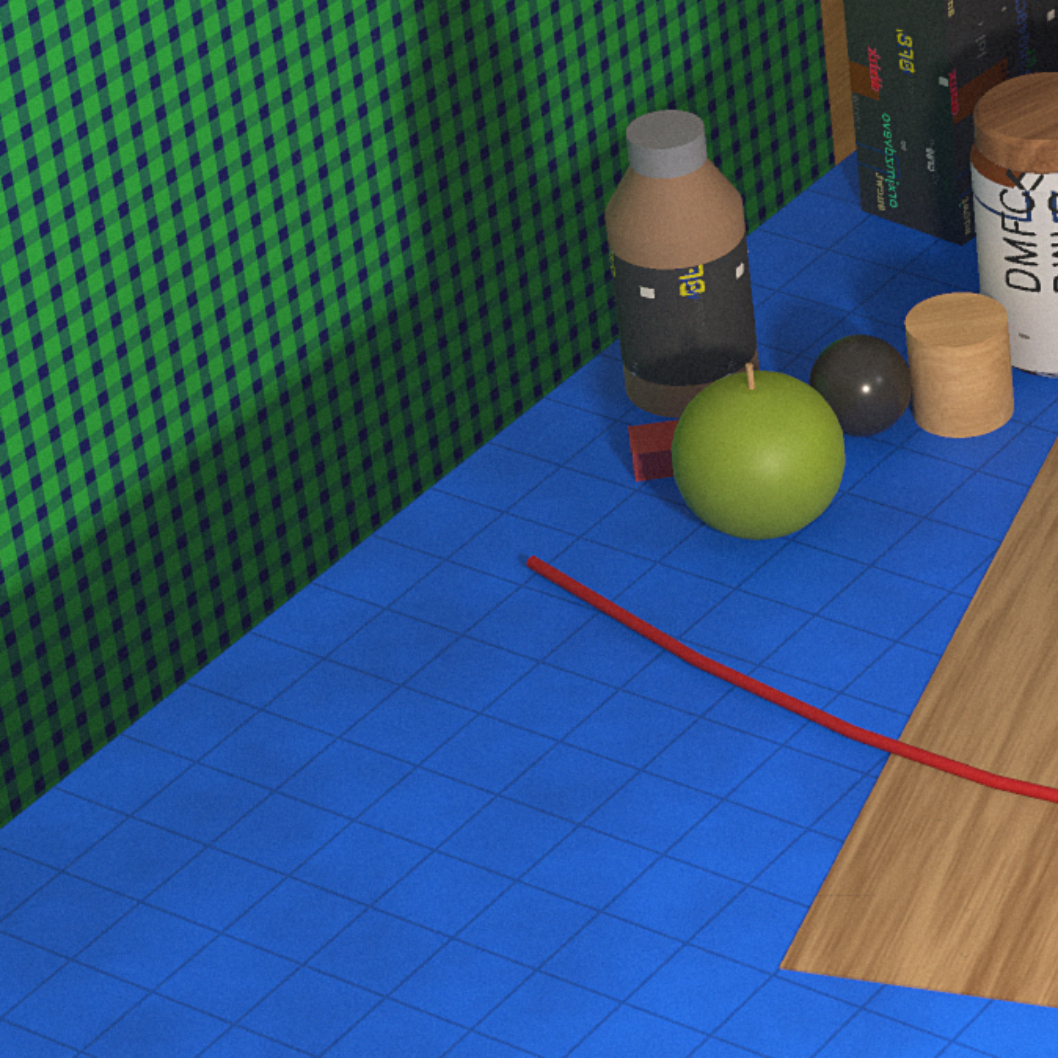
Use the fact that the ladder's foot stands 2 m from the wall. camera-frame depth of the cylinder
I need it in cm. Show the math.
Physical size ≈ 5.5 cm
Opposite edges: (954, 294), (965, 436)
Apparent size = sqrt((965 - 954)^2 + (436 - 294)^2) = 142 px
Focal length ≈ 5450 px
Distance = focal length * physical size / apparent size = 5450 * 5.5 / 142 = 211.1 cm
